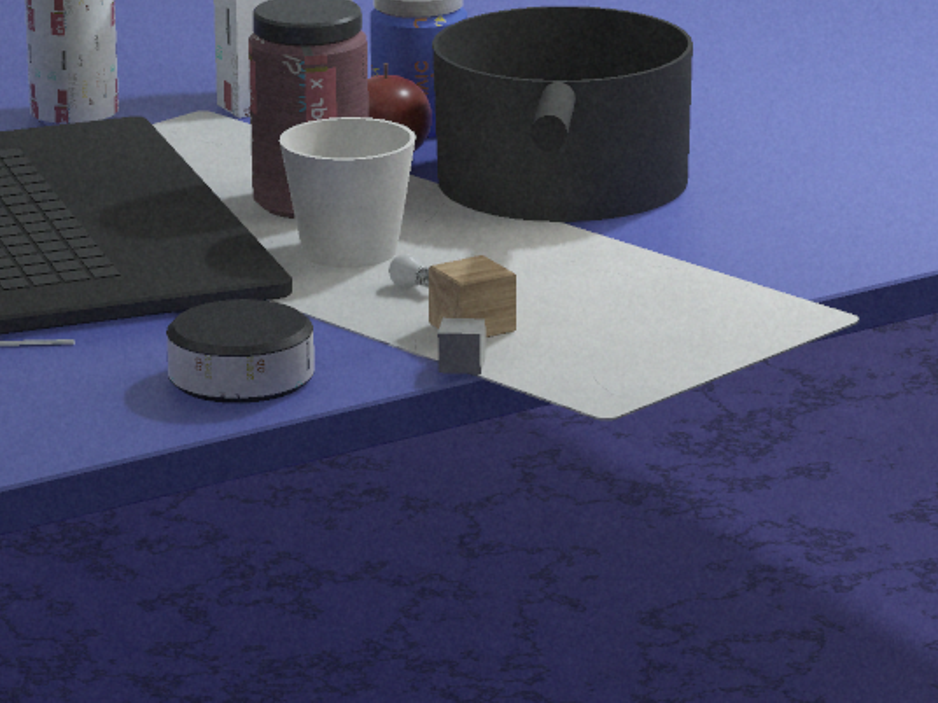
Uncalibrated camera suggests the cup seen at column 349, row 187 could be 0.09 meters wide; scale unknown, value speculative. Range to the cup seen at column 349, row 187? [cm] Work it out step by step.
Actual size ≈ 7.1 cm
Endpoints: (291, 192), (405, 192)
Size in the image = 405 − 291 = 114 px
Focal length ≈ 4270 px
Depth = focal length × actual size ÷ size in the image = 4270 × 7.1 ÷ 114 = 265.9 cm
